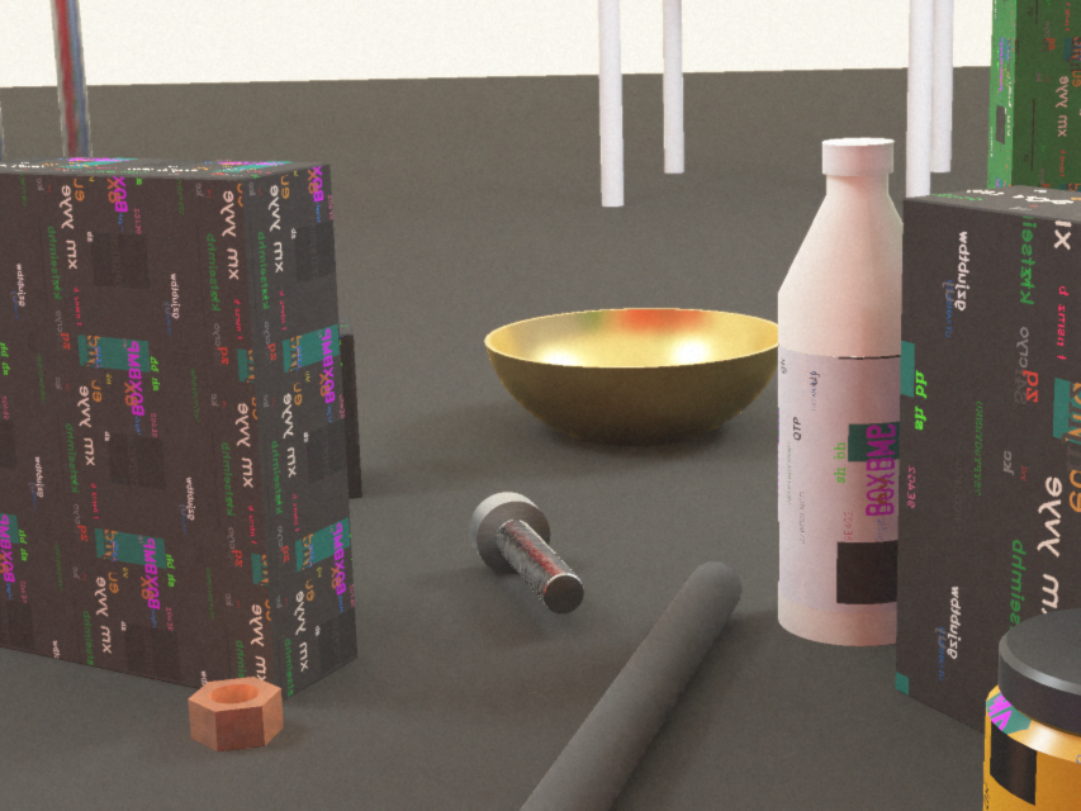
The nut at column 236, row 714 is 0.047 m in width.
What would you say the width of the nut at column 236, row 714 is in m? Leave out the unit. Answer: 0.047
